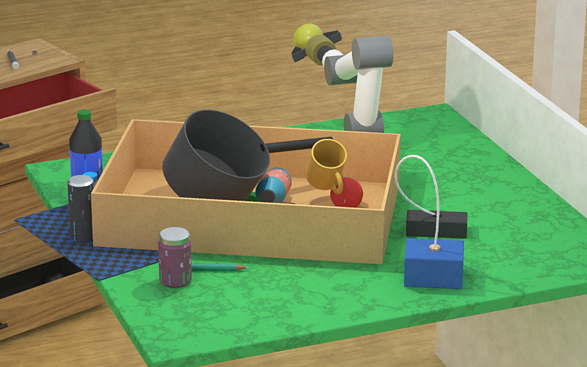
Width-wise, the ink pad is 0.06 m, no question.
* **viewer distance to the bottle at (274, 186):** 4.09 m
